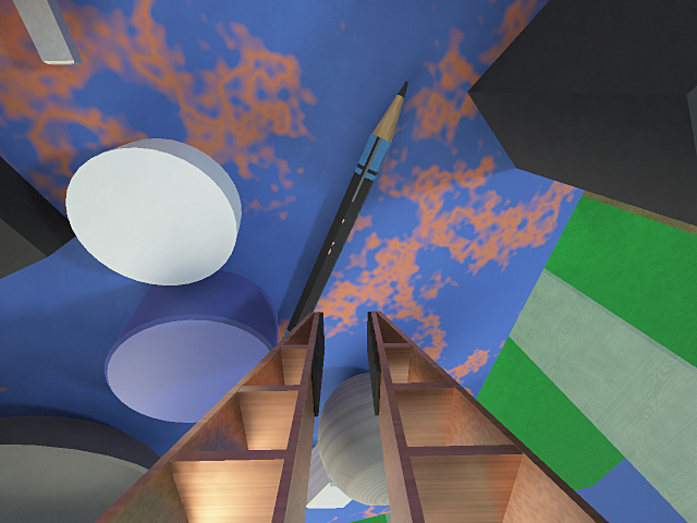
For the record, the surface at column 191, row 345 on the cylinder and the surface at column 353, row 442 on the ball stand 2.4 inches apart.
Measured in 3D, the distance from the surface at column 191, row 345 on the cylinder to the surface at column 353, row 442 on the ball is 2.4 inches.
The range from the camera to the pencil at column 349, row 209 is 3.1 inches.
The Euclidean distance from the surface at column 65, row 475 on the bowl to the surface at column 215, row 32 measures 6.6 inches.
